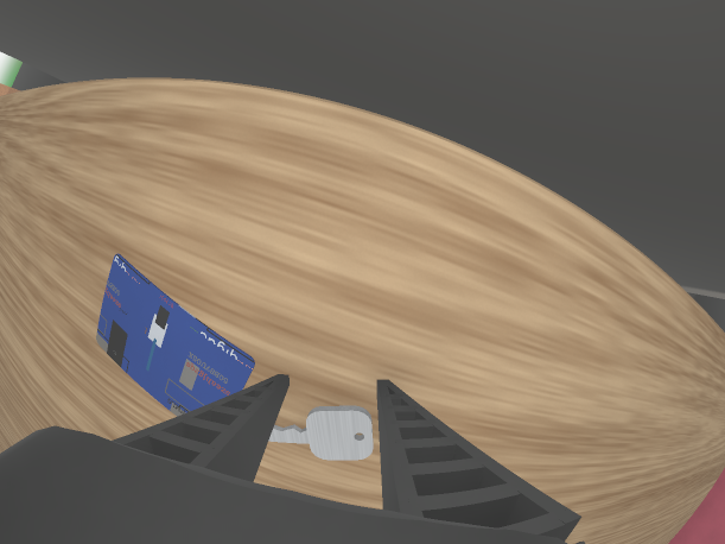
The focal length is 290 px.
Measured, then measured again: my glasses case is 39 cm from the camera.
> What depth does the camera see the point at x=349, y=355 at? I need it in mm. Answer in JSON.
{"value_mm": 101}
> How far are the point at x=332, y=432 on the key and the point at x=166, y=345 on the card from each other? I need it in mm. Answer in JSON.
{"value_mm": 79}
